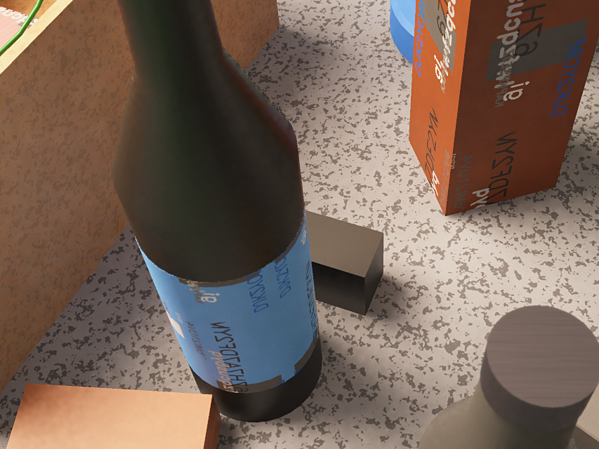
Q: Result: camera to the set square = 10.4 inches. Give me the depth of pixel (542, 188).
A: Approximately 20.9 inches.
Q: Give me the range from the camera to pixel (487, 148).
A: 18.9 inches.
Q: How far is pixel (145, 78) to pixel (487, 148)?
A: I get 10.4 inches.
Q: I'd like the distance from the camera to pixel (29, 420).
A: Roughly 17 inches from the viewpoint.
